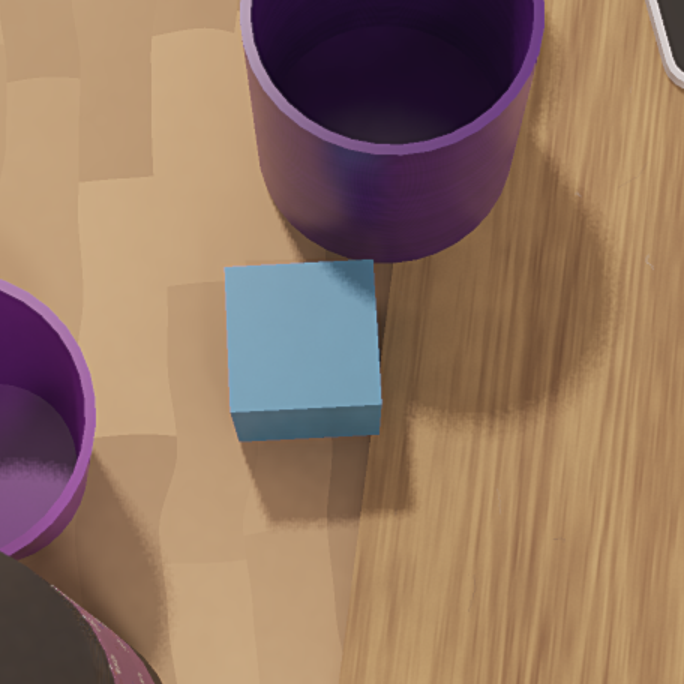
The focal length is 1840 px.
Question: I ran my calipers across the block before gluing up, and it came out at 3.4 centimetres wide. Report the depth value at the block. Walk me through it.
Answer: Physical size = 3.4 cm (your figure)
Opposite edges: (228, 354), (377, 346)
Size in the image = √((377 - 228)² + (354 - 346)²) = 149 px
Depth = focal length · physical size / size in the image = 1840 · 3.4 / 149 = 42.0 cm
